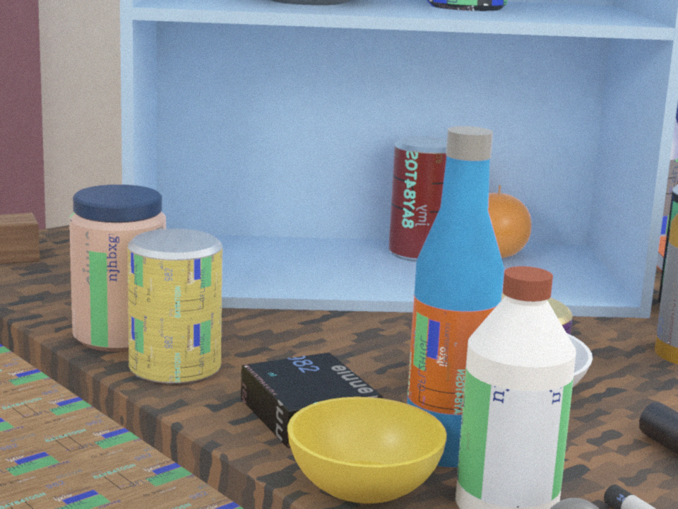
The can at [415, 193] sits 120.7 cm from the camera.
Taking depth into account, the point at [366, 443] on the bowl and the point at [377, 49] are 55 cm apart.
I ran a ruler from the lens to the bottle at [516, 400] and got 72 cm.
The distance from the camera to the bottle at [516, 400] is 72 cm.
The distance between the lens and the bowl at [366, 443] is 82.2 cm.
